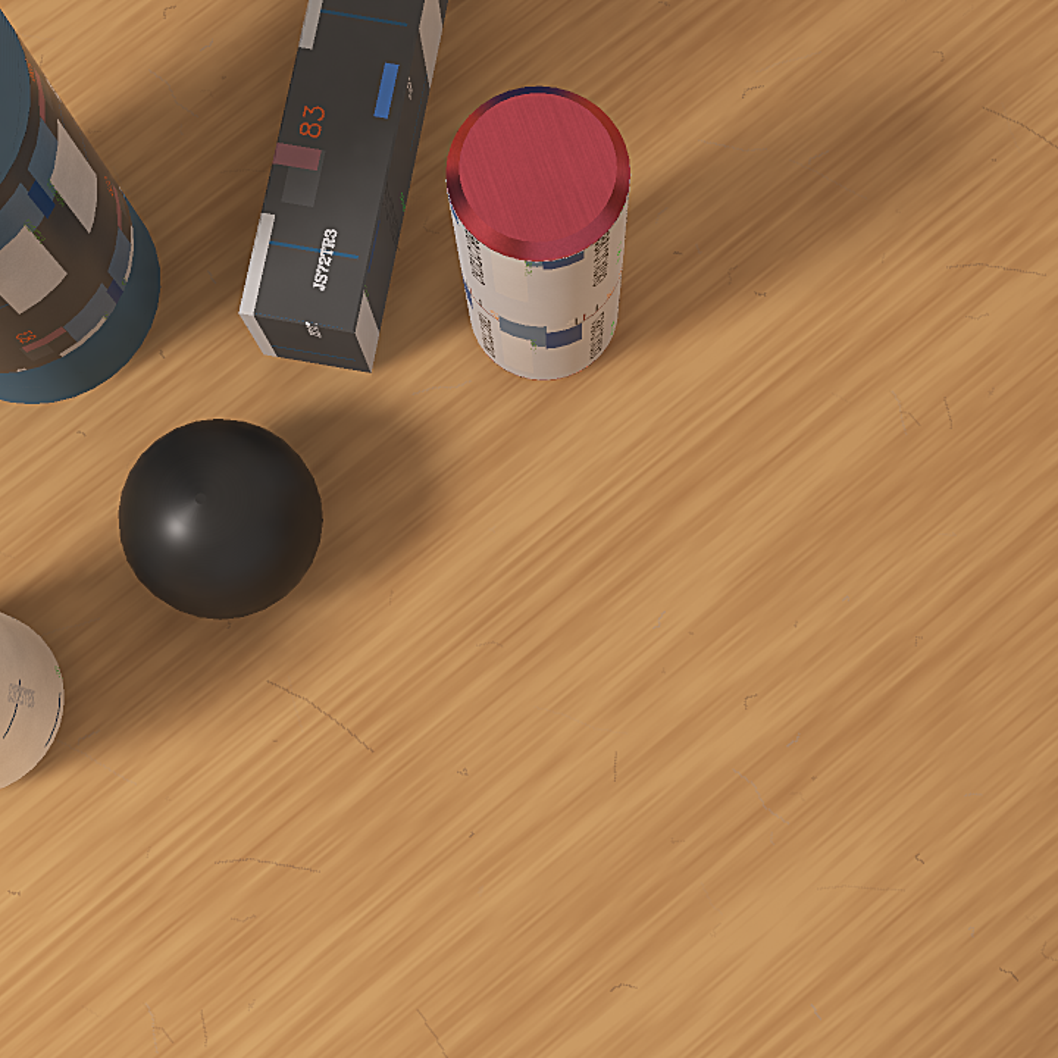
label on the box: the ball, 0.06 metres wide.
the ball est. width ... 0.06 metres
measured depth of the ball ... 0.51 metres
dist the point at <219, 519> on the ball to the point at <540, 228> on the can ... 0.13 metres
